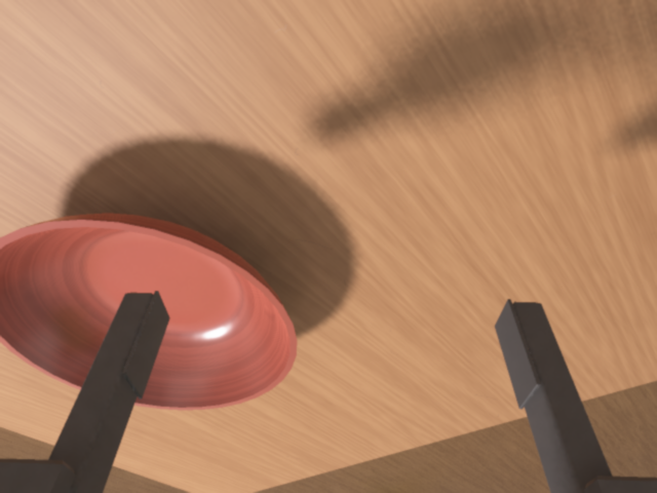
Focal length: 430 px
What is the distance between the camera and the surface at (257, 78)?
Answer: ~13.7 centimetres
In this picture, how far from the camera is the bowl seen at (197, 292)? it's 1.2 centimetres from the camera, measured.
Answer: About 20.3 centimetres, going by the photo. Is 1.2 centimetres a typo?
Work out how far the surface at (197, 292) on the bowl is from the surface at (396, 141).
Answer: ~11.7 centimetres
